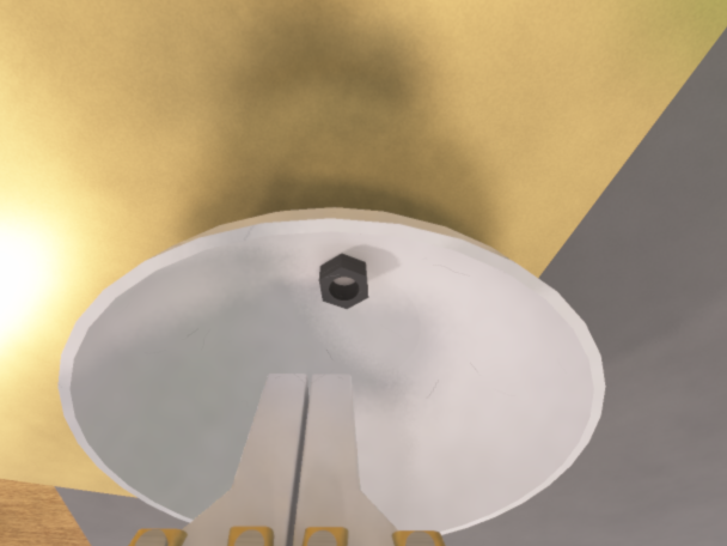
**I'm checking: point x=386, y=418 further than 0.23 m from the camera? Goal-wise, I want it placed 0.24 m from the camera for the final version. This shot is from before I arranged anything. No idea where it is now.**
Nope

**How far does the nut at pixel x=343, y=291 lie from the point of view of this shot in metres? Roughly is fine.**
0.15 m

